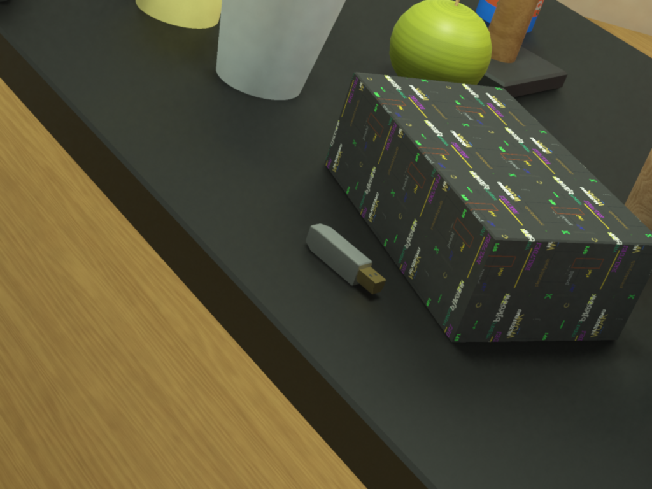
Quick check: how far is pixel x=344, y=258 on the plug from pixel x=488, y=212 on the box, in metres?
~0.076 meters
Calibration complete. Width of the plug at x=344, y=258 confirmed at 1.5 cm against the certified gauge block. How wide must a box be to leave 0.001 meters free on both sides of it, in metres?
0.017 meters
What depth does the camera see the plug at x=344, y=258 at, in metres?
~0.563 meters
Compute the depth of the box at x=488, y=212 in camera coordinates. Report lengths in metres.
~0.535 meters
